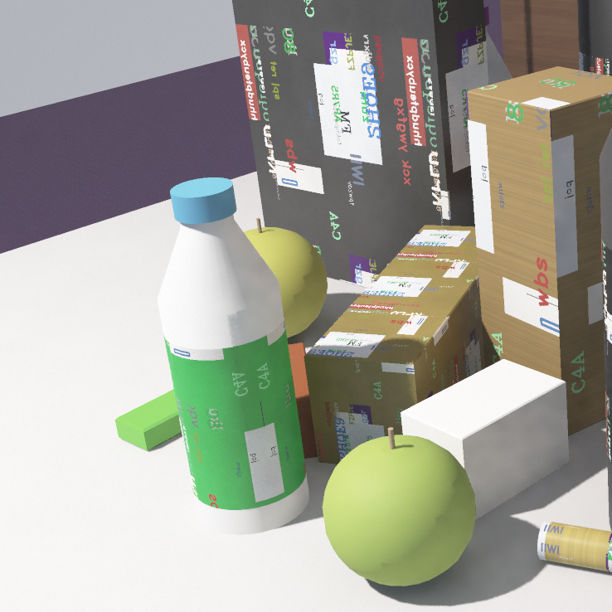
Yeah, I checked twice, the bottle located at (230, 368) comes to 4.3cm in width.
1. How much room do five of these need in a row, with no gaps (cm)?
21.5 cm
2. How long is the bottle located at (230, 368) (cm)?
Around 13.3 cm
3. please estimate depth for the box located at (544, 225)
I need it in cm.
Around 46.7 cm
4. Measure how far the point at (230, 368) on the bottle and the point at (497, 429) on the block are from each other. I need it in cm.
Around 9.9 cm
